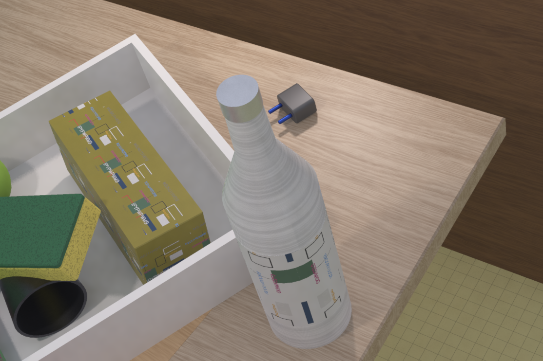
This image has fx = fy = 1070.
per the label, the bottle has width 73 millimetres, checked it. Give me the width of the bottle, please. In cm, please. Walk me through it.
Real size ≈ 7.3 cm (as stated)
No estimate is needed, so the answer is 7.3 cm.
